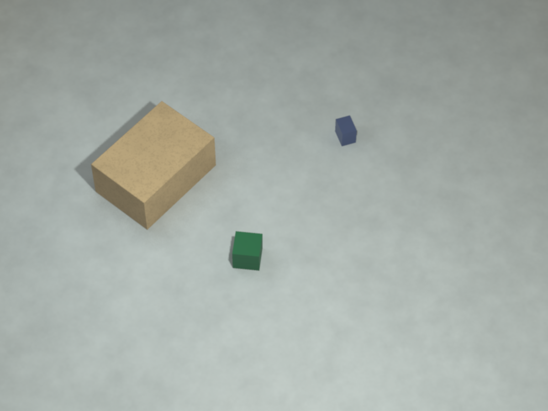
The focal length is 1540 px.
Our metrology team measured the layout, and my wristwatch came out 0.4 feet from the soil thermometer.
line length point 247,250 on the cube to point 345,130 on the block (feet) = 1
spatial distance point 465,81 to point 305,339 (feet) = 2
